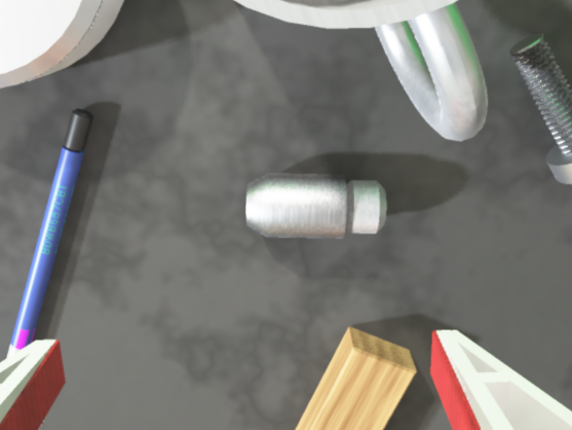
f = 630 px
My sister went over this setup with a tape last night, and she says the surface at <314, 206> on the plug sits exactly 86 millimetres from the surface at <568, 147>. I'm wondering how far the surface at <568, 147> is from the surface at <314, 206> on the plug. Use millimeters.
86
